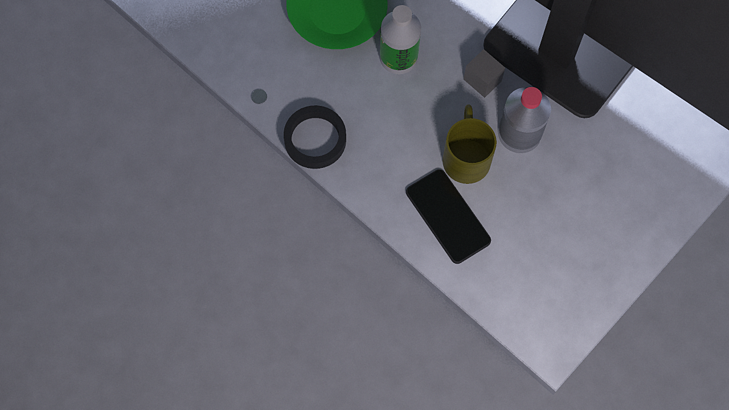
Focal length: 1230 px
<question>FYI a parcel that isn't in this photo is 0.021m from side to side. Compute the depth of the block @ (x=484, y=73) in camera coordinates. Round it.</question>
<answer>2m</answer>
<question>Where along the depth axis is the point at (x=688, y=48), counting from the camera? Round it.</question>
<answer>1.8m</answer>
